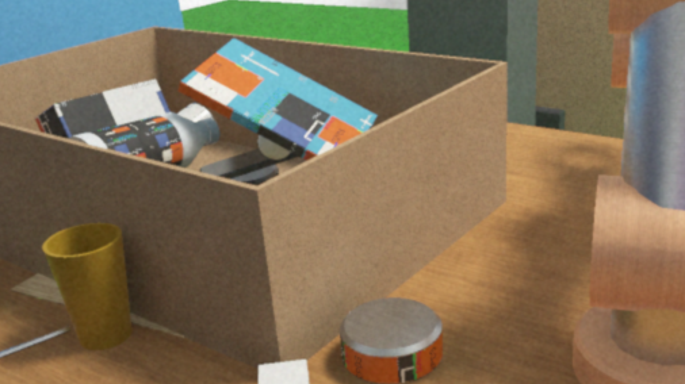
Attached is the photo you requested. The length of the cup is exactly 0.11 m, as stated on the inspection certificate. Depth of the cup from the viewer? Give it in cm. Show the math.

Real size = 11.0 cm (as stated)
Opposite edges: (80, 224), (94, 349)
Size in the image = √((94 - 80)² + (349 - 224)²) = 126 px
Focal length ≈ 770 px
Distance from the camera = focal length × real size / size in the image = 770 × 11.0 / 126 = 67.2 cm
